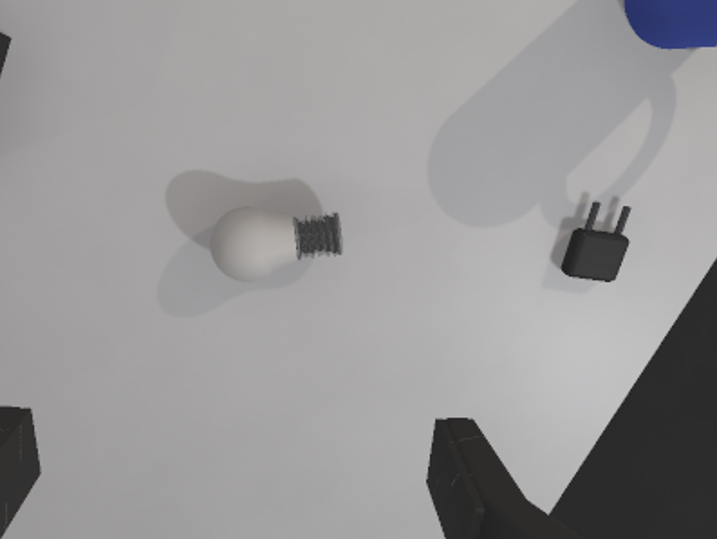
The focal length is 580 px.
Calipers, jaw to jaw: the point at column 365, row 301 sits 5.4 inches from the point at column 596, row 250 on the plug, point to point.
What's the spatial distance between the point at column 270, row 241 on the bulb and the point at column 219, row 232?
1.1 inches
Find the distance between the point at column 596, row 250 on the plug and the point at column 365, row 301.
5.4 inches
